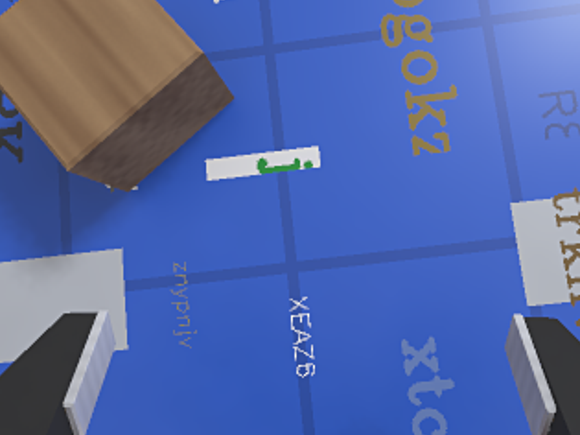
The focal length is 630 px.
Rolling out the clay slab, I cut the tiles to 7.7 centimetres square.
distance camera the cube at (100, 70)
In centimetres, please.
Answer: around 12.2 centimetres
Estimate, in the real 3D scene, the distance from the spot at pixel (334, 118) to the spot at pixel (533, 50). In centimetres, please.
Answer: around 5.1 centimetres
